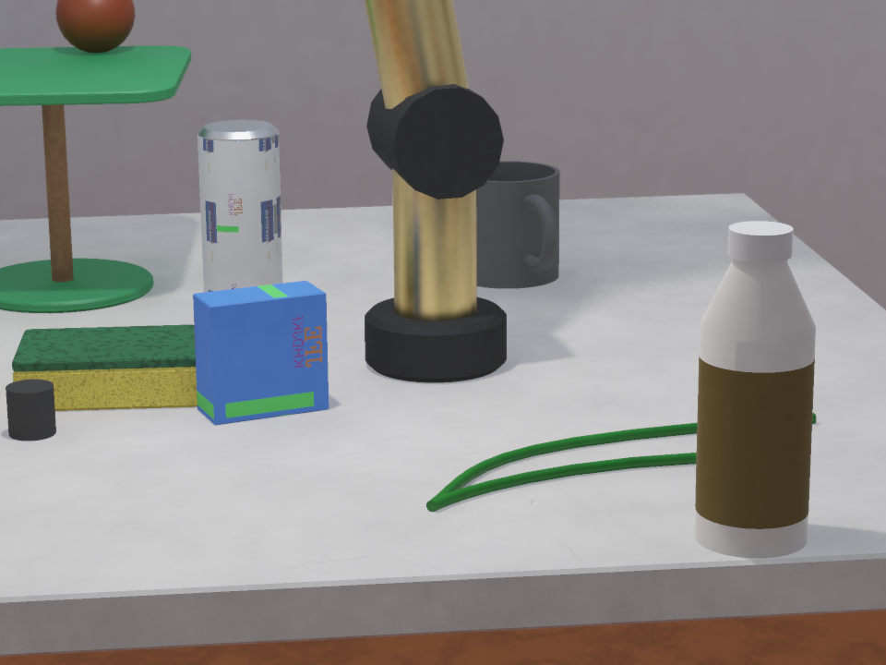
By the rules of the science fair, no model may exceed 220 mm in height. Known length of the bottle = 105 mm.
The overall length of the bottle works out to 105 mm.
